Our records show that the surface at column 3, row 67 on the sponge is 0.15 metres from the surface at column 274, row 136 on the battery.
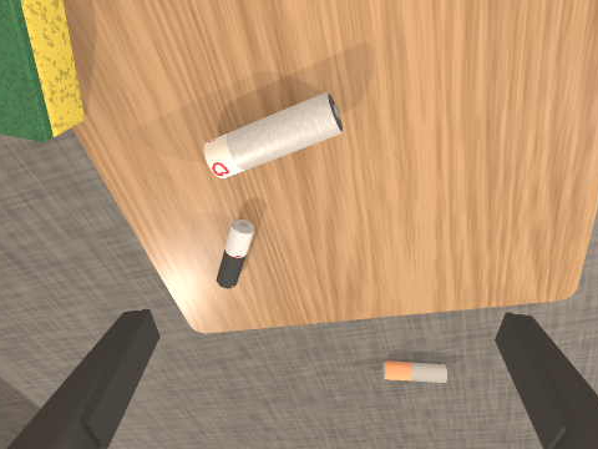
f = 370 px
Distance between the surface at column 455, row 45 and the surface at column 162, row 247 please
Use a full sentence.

Between the surface at column 455, row 45 and the surface at column 162, row 247, the distance is 0.27 metres.

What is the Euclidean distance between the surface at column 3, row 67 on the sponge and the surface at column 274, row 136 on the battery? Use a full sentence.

The direct distance between the surface at column 3, row 67 on the sponge and the surface at column 274, row 136 on the battery works out to 0.15 metres.

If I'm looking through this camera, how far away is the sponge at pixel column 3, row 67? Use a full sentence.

The depth of the sponge at pixel column 3, row 67 is 0.21 metres.

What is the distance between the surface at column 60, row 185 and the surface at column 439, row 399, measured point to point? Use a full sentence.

Measured in 3D, the distance from the surface at column 60, row 185 to the surface at column 439, row 399 is 0.44 metres.

